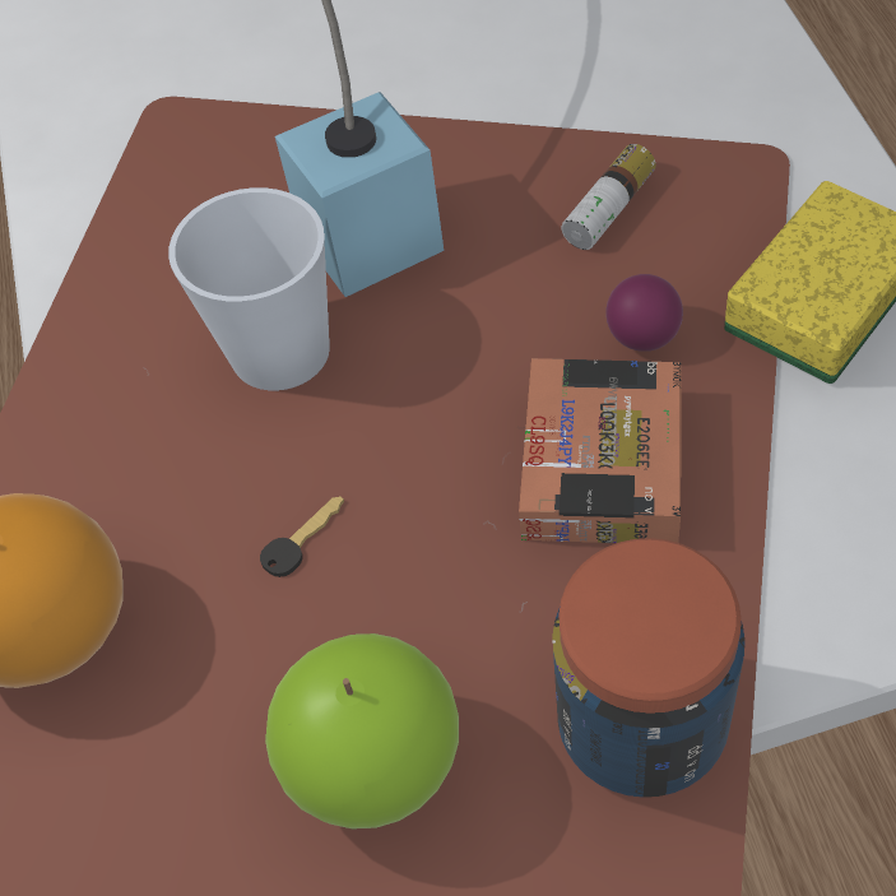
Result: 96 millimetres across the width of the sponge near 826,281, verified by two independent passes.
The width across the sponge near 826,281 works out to 96 millimetres.
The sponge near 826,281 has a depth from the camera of 933 millimetres.
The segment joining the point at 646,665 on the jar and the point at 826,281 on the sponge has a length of 375 millimetres.
